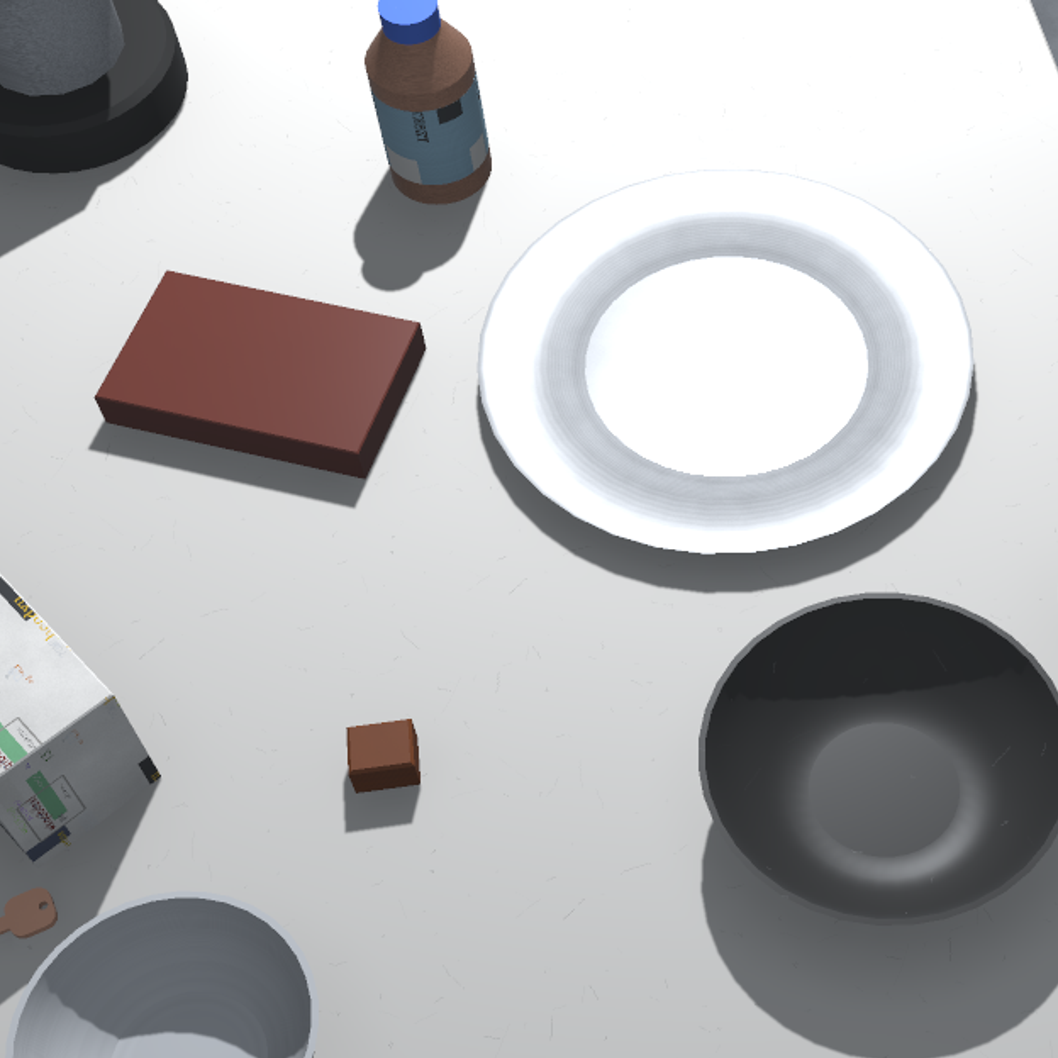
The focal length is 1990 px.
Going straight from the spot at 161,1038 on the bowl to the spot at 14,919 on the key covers 91 millimetres.
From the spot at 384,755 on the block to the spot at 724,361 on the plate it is 282 millimetres.
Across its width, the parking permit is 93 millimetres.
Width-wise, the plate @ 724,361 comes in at 252 millimetres.
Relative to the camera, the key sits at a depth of 863 millimetres.
